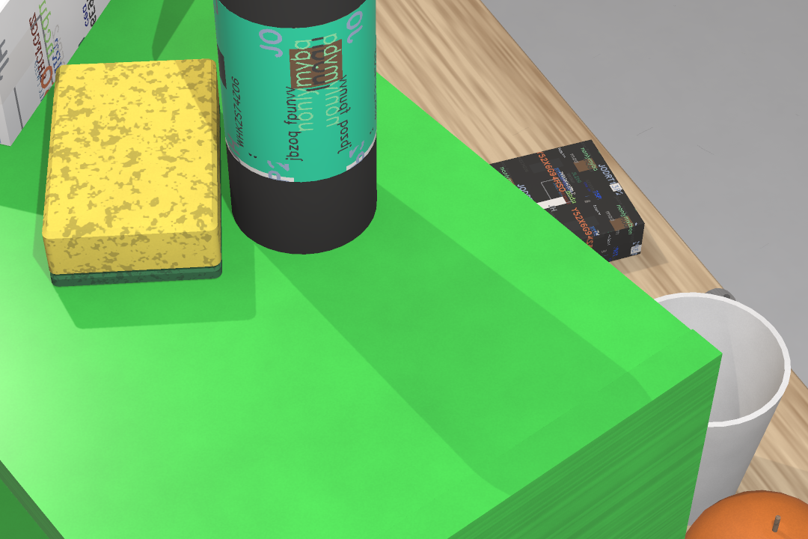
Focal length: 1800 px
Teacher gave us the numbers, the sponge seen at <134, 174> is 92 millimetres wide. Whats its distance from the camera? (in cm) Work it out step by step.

Physical size = 9.2 cm (as stated)
Edge pixels: (47, 176), (220, 168)
Size in the image = √((220 - 47)² + (176 - 168)²) = 173 px
Distance from the camera = focal length × physical size / size in the image = 1800 × 9.2 / 173 = 95.7 cm
